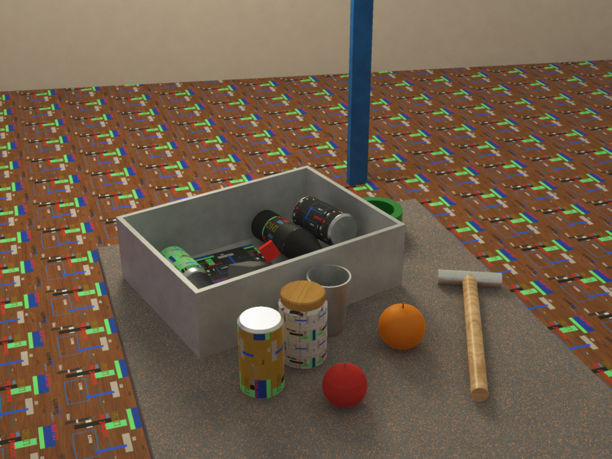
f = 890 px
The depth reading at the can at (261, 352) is 1.25 meters.
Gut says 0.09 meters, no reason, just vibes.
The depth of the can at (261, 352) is 1.25 meters.
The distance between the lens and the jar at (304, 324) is 1.31 meters.
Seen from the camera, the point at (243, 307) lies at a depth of 1.38 meters.
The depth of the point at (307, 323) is 1.31 meters.
